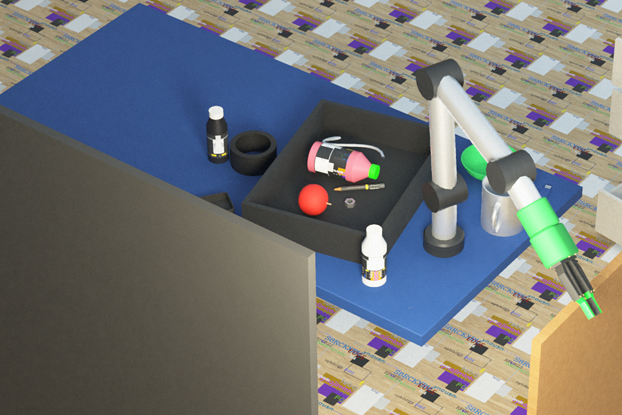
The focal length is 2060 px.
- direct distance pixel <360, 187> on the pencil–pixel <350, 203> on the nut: 6cm
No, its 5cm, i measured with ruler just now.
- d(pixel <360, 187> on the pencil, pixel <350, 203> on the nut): 5cm
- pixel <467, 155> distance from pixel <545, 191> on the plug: 15cm
